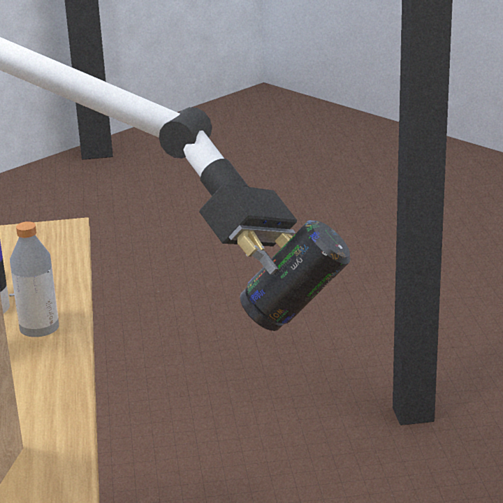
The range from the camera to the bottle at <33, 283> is 5.9 ft.
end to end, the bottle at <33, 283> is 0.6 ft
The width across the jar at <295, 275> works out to 0.2 ft.
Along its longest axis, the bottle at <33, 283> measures 0.6 ft.
